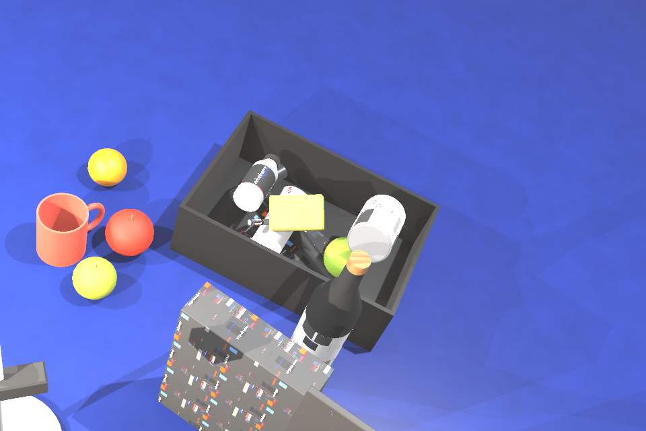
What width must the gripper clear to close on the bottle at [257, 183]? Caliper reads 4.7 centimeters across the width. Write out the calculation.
True span = 4.7 cm (given)
There's nothing to calculate: the width is 4.7 cm.
